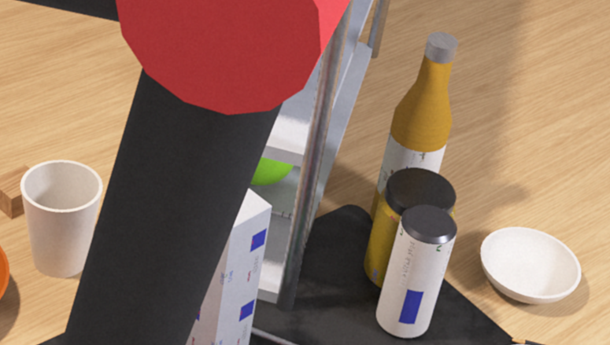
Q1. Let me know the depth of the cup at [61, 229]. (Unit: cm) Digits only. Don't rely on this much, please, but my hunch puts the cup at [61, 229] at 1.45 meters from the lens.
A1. 111.2

